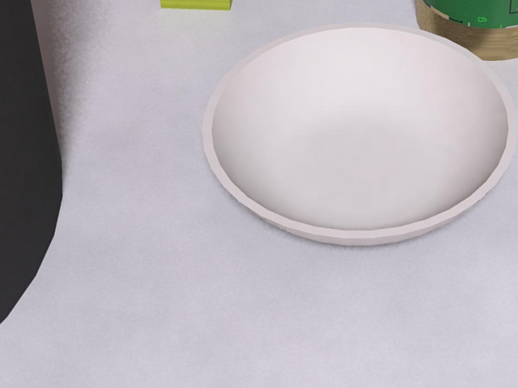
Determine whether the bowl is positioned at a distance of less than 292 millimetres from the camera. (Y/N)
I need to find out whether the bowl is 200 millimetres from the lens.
N.
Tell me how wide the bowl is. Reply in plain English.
For the bowl, the width is 99 millimetres.
